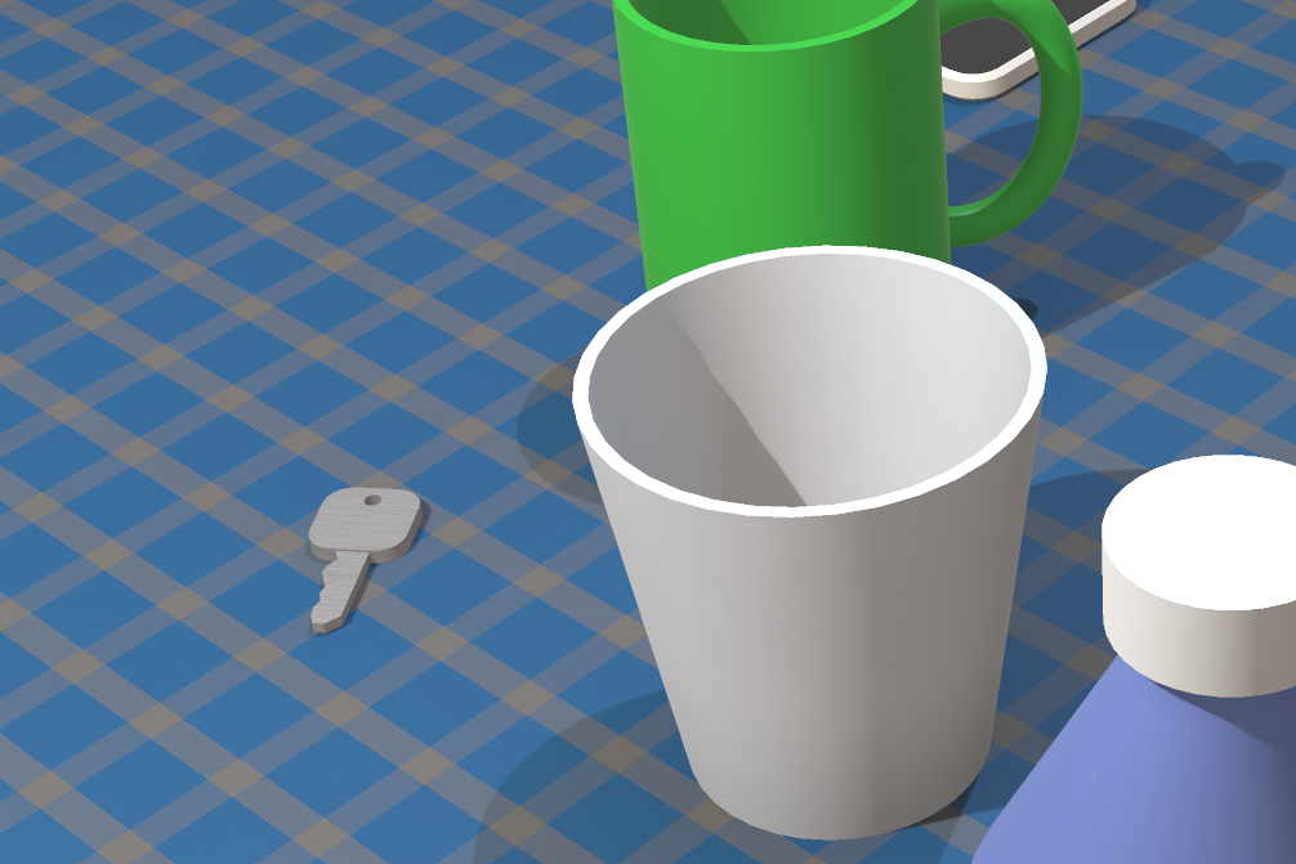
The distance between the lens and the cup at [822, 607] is 57.5 cm.
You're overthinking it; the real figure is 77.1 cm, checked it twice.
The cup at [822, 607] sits 77.1 cm from the camera.
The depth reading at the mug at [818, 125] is 91.9 cm.
